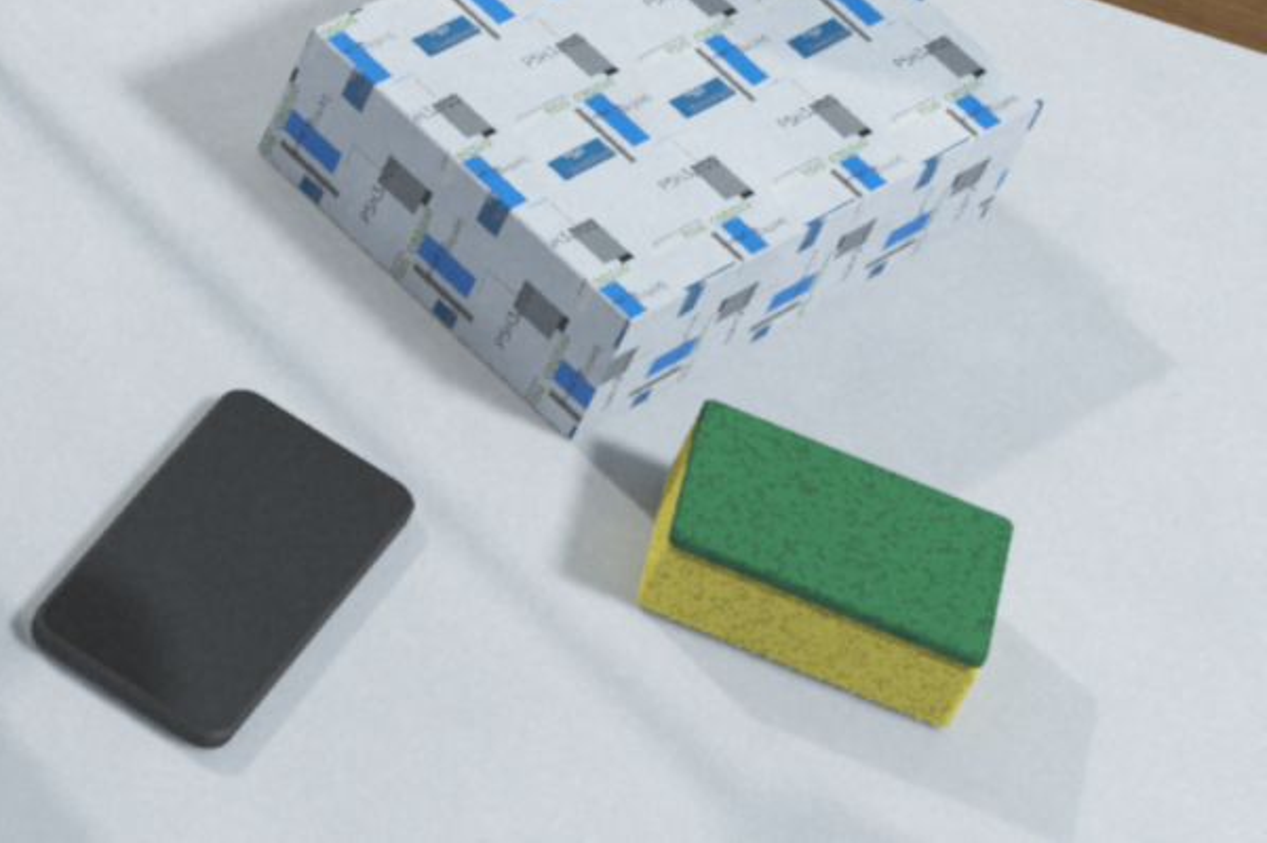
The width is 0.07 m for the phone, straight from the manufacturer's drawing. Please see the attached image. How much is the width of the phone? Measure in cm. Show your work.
Physical size = 7.0 cm (as stated)
So the width is 7.0 cm.
